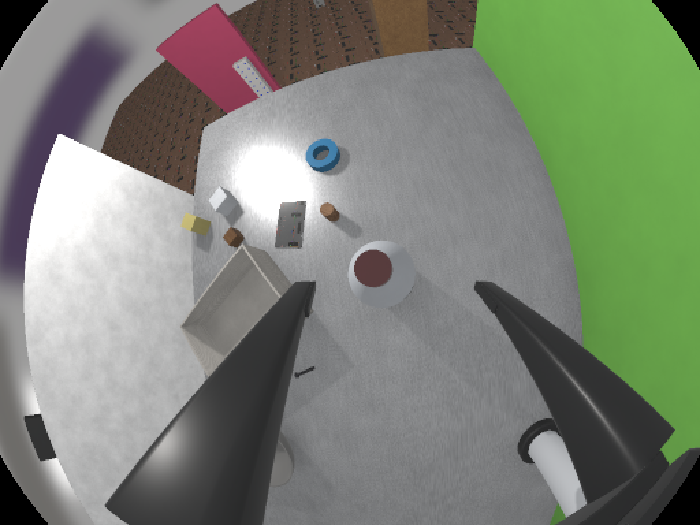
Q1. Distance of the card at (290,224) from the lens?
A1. 42.6 cm

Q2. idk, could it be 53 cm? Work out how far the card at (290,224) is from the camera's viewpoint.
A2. 42.6 cm

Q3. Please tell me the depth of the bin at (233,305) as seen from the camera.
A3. 43.5 cm

